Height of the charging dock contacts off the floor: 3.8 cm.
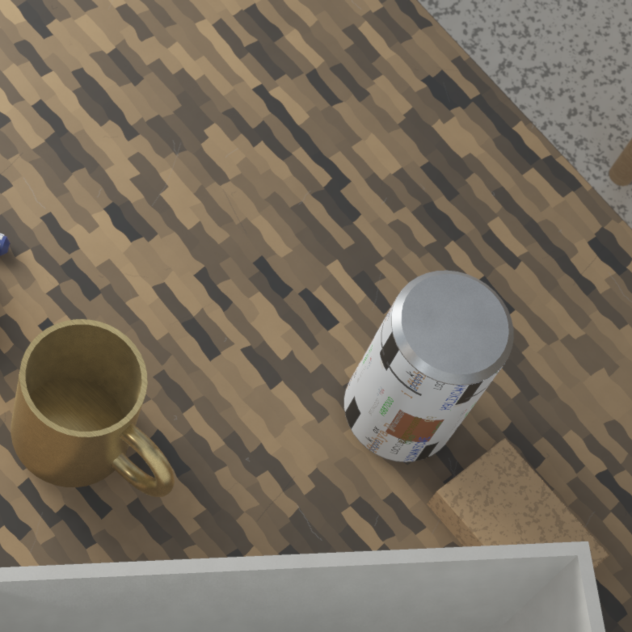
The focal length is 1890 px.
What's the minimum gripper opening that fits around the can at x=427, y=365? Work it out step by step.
Distance from the camera: about 100.2 cm
Edge pixels: (376, 333), (477, 400)
Size in the image = sqrt((477 - 376)^2 + (400 - 333)^2) = 121 px
Actual size = distance from the camera * size in the image / focal length = 100.2 * 121 / 1890 = 6.4 cm
